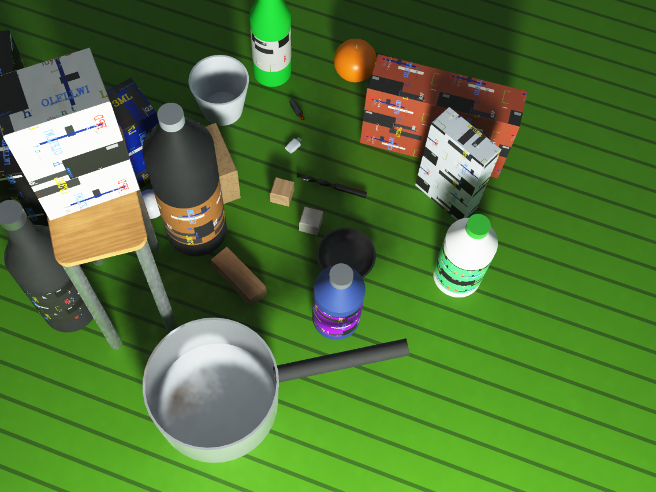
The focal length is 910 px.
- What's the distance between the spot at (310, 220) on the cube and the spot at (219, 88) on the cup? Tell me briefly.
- Looks like 274 mm.
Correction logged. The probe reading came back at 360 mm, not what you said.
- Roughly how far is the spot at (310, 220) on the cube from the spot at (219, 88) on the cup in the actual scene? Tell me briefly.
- The answer is 360 mm.
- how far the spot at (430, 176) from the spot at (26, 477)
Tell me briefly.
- I get 898 mm.
